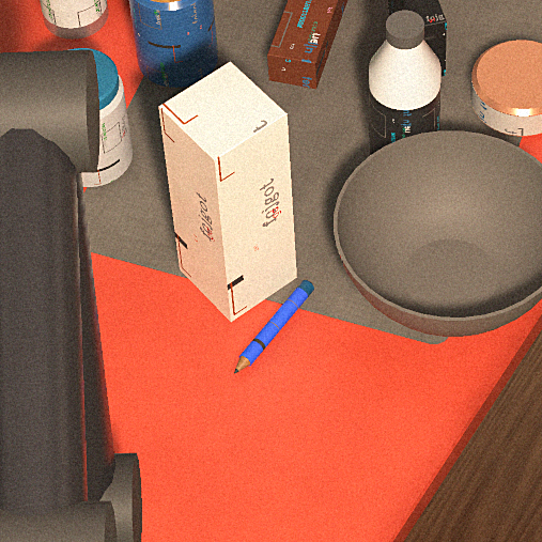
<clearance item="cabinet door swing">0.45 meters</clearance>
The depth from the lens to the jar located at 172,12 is 1.85 meters.
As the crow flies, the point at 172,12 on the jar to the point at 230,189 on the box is 0.25 meters.
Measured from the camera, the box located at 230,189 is 1.65 meters away.
